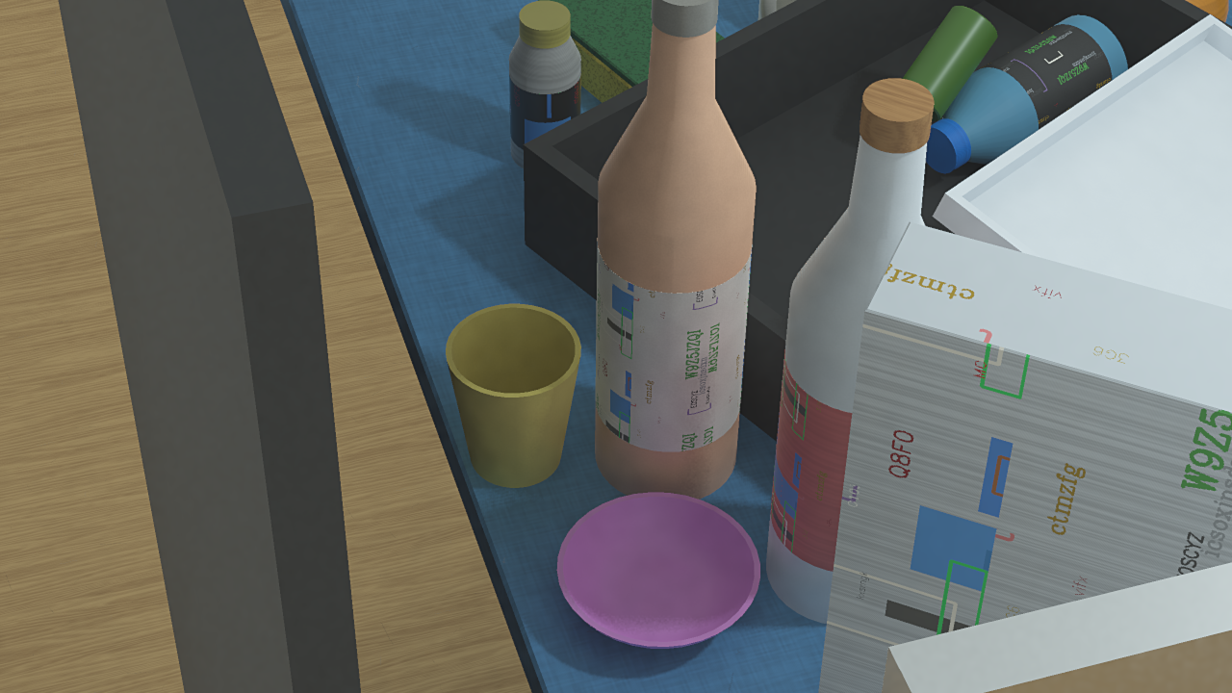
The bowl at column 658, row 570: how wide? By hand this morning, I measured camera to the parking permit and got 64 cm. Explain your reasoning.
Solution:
Depth: about 115.8 cm
Edge pixels: (557, 570), (759, 570)
Span in the image = 759 - 557 = 202 px
Focal length: about 2320 px
True span = depth * span in the image / focal length = 115.8 * 202 / 2320 = 10.1 cm
